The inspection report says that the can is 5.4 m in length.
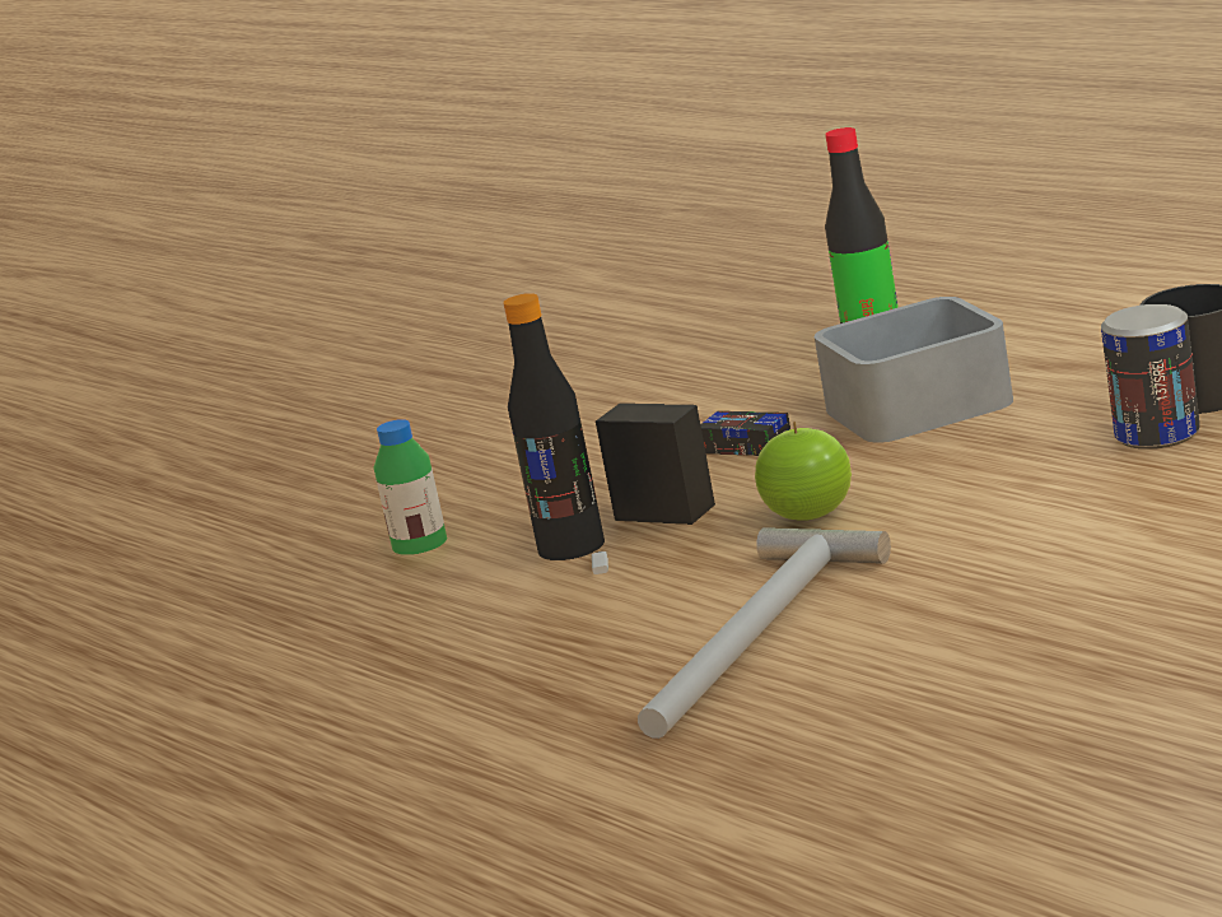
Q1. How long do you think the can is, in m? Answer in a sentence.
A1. I think there's been a mix-up: it looks like 0.13 m, not 5.4 m.

